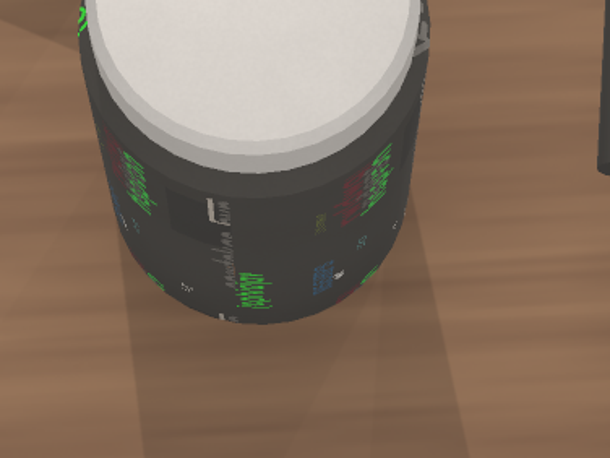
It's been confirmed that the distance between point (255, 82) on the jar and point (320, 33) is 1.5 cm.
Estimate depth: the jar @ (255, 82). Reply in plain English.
Seen from the camera, the jar @ (255, 82) lies at a depth of 49.2 cm.
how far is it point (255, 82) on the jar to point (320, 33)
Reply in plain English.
A string stretched from point (255, 82) on the jar to point (320, 33) would measure 1.5 cm.
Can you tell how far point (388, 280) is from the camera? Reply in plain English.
The depth of point (388, 280) is 61.1 cm.
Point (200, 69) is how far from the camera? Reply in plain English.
The depth of point (200, 69) is 49.3 cm.
